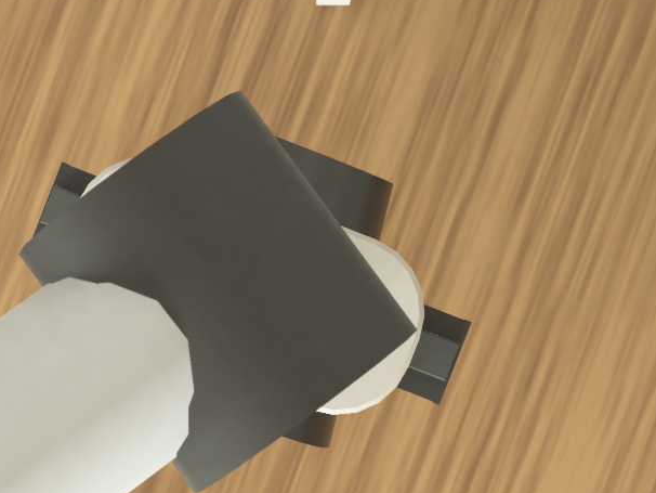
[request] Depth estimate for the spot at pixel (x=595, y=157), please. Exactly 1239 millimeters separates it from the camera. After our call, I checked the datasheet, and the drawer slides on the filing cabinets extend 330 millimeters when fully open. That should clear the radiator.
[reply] 1239 millimeters.
